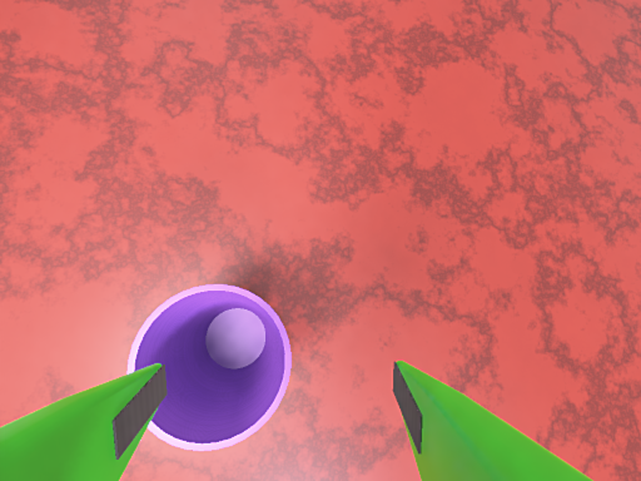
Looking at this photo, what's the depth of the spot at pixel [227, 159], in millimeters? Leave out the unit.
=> 295
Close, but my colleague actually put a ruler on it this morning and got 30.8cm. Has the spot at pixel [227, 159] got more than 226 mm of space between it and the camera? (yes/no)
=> yes
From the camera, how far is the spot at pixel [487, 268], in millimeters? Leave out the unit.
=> 329
